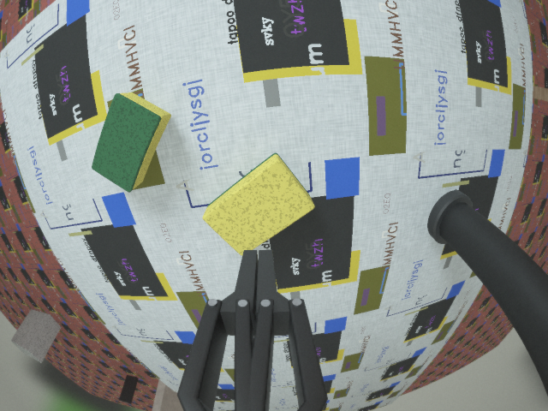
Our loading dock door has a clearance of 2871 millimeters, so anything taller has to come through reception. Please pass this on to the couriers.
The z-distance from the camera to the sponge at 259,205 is 251 millimeters.
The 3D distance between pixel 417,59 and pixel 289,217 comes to 251 millimeters.
